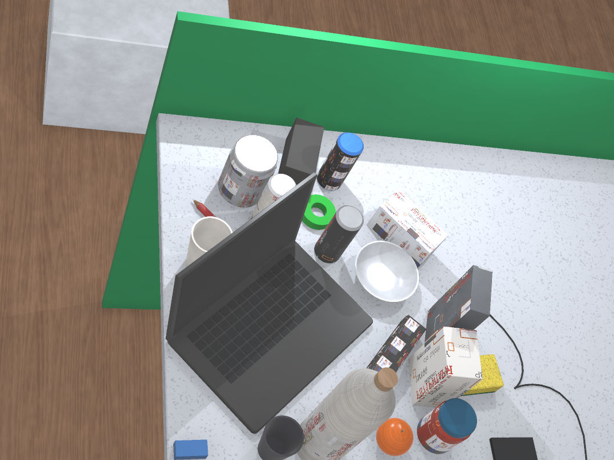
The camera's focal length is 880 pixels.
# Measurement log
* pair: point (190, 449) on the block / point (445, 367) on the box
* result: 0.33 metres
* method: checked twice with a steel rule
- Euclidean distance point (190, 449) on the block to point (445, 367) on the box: 0.33 metres
